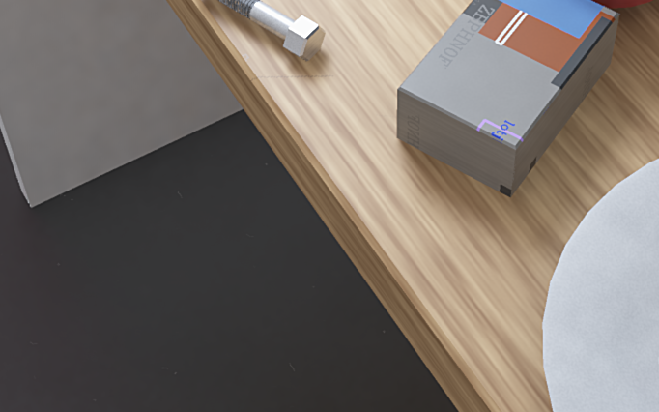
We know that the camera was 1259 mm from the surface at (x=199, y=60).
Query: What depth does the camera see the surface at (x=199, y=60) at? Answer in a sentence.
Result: No need to estimate: it's 1259 mm.
